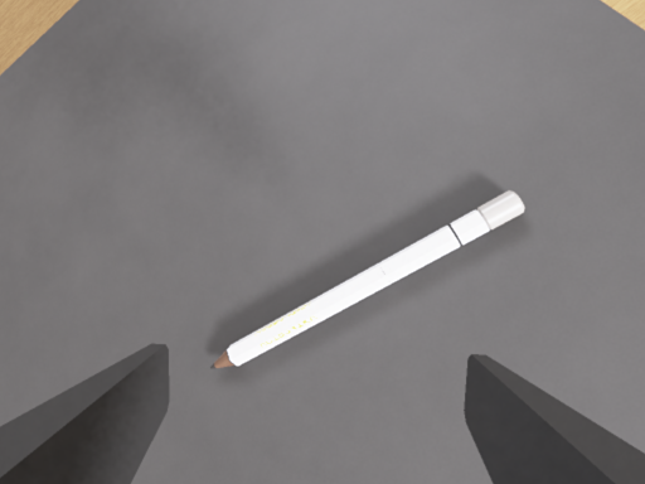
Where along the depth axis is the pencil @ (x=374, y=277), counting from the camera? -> 170mm.
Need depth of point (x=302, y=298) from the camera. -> 189mm.
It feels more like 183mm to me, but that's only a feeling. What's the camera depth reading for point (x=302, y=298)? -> 189mm.
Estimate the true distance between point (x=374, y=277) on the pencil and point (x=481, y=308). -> 41mm.
